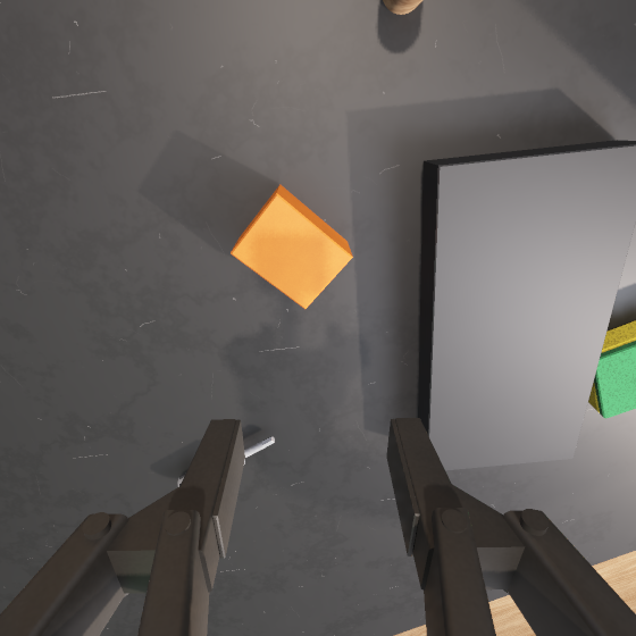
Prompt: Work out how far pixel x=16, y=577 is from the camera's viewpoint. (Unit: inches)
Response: 17.4 inches

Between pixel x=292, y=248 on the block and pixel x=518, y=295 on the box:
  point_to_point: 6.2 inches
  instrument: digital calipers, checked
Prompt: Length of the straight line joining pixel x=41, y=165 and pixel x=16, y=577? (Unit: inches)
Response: 18.3 inches

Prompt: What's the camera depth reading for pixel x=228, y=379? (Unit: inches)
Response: 13.1 inches

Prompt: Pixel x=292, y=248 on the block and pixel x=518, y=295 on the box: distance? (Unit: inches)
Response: 6.2 inches

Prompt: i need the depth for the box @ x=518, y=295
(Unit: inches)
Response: 10.6 inches

